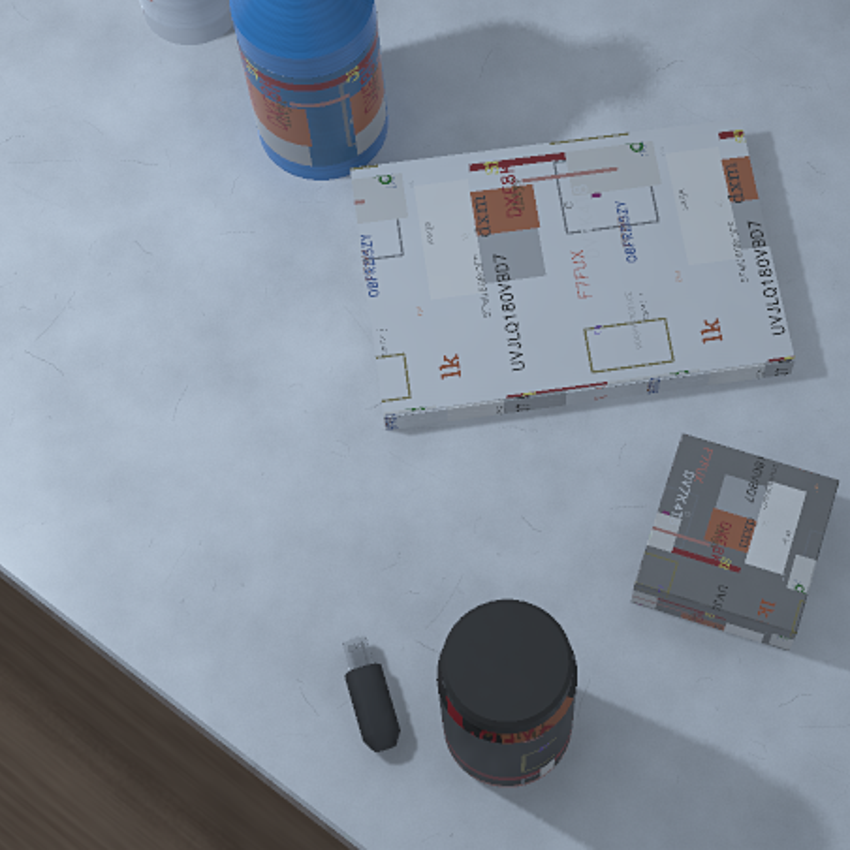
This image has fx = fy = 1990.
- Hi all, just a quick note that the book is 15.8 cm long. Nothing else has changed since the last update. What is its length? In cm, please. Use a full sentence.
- The longest visible dimension of the book is 15.8 cm.
